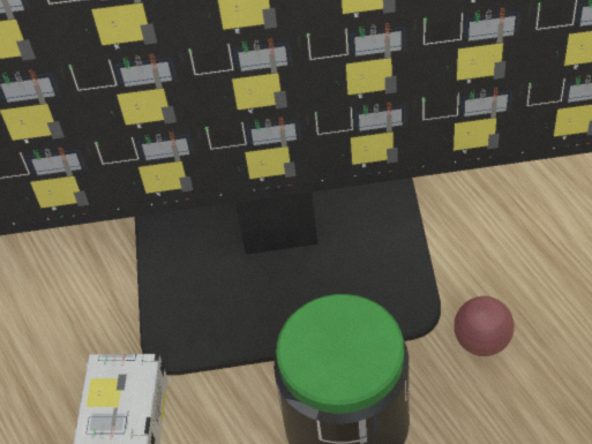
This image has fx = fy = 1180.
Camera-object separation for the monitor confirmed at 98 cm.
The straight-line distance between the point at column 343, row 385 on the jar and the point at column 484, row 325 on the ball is 18 cm.
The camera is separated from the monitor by 98 cm.
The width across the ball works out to 5 cm.
